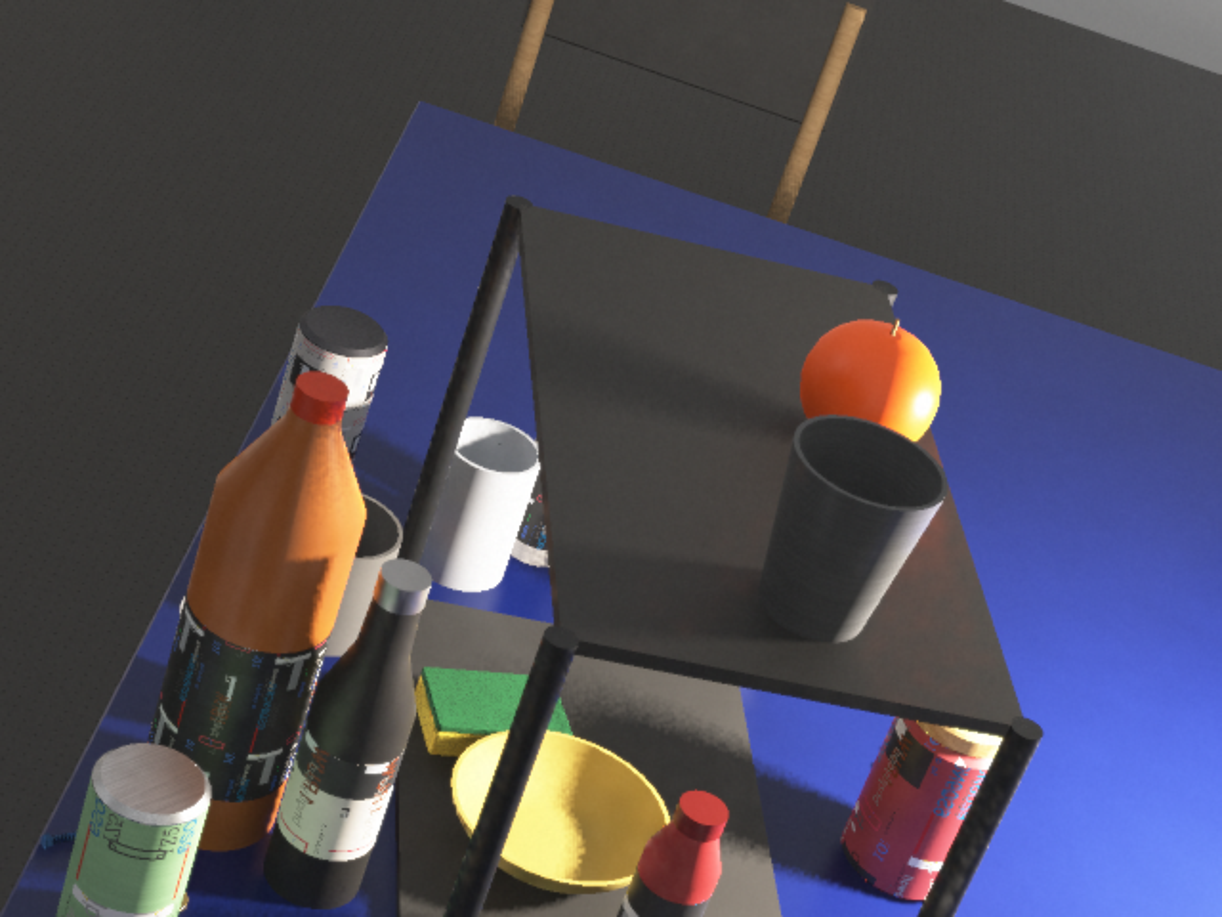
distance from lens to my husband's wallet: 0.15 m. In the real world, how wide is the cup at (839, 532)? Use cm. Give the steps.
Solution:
Depth ≈ 134.9 cm
Opposite edges: (782, 492), (899, 566)
Apparent size = √((899 - 782)² + (566 - 492)²) = 138 px
Focal length ≈ 2640 px
Real size = depth · apparent size / focal length = 134.9 · 138 / 2640 = 7.1 cm
